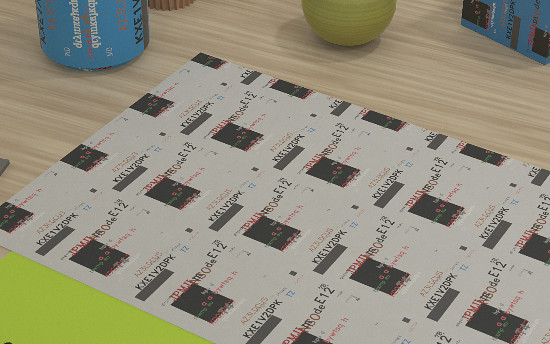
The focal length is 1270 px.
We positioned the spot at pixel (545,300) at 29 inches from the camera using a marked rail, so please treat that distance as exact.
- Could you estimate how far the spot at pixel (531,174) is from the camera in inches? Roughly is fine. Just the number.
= 33
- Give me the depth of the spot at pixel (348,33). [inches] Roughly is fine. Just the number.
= 37
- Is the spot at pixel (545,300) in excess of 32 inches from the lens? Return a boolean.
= False
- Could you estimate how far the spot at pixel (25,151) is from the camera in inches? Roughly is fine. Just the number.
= 34
